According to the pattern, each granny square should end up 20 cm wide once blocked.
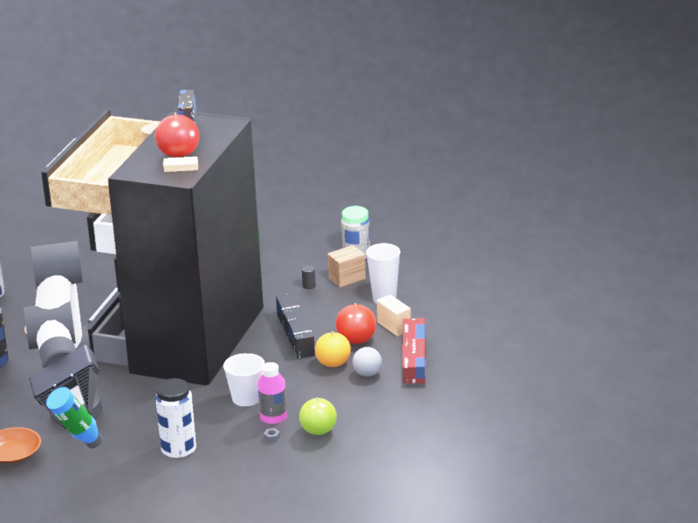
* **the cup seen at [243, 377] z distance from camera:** 353 cm.
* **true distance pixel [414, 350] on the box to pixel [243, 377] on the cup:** 35 cm.
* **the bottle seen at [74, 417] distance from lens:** 307 cm.
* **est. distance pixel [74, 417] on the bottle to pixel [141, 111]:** 181 cm.
